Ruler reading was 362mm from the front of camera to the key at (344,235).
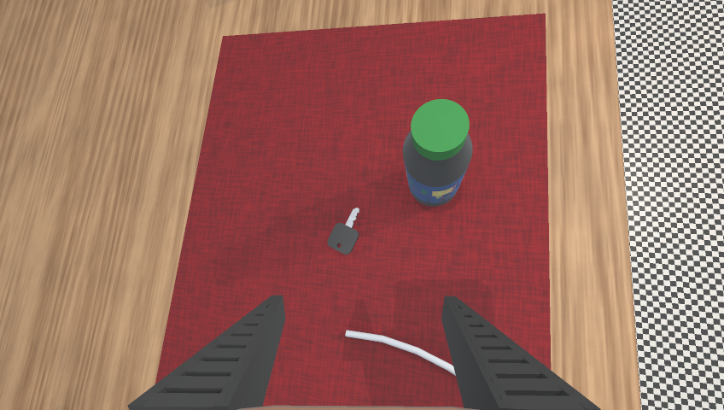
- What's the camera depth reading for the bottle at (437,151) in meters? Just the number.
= 0.208
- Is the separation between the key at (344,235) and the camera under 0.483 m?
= yes
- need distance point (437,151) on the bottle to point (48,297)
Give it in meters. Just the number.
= 0.574
